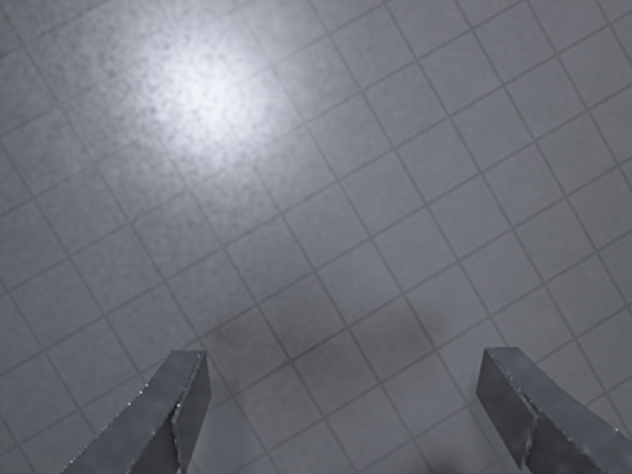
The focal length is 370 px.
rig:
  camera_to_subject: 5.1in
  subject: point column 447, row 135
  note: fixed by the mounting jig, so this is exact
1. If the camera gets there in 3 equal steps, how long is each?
1.7in
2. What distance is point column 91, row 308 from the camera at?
4.7in
